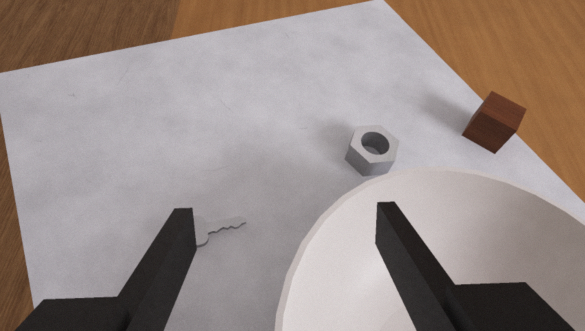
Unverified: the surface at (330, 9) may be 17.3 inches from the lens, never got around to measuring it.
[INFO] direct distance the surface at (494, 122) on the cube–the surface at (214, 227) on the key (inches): 8.4
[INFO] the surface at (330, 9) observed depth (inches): 15.1
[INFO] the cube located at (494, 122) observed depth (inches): 11.3
